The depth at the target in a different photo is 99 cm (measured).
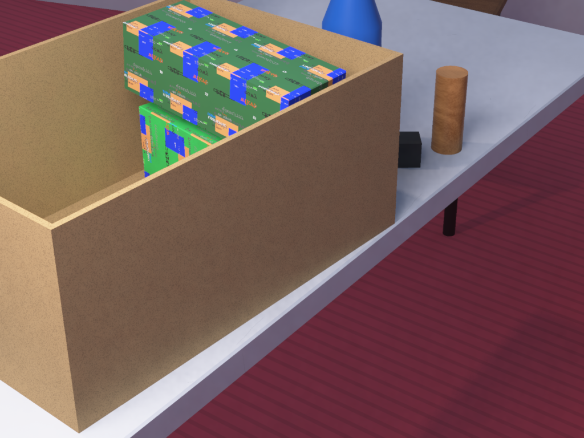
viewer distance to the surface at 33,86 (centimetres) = 96.9
